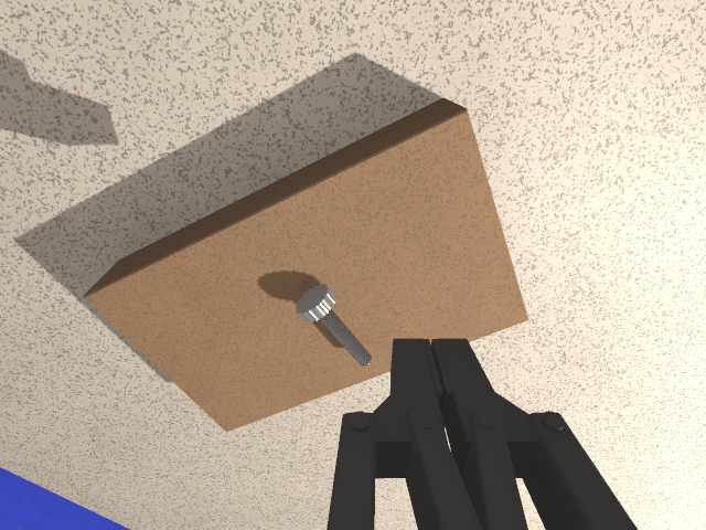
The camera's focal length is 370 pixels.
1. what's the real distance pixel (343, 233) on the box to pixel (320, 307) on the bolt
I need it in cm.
3.6 centimeters
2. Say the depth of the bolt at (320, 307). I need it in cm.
17.1 centimeters
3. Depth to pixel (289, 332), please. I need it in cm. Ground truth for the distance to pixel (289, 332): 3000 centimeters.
That 3000 centimeters doesn't fit this picture. I'd estimate 20.1 centimeters.
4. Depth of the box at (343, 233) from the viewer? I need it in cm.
17.2 centimeters
